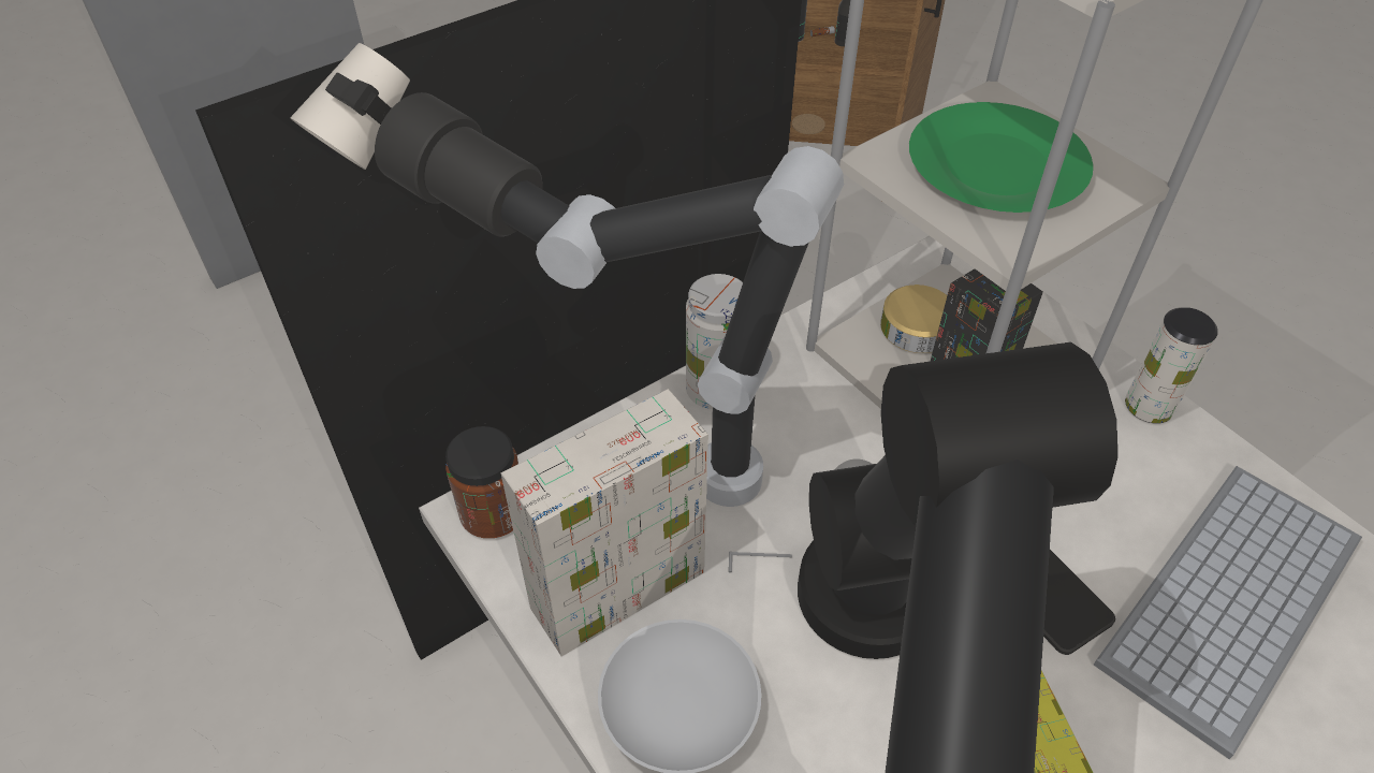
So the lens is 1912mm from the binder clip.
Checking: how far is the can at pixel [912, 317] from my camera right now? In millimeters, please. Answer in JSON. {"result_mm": 1200}
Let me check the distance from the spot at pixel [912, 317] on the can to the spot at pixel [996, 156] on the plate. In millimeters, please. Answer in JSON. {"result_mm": 233}
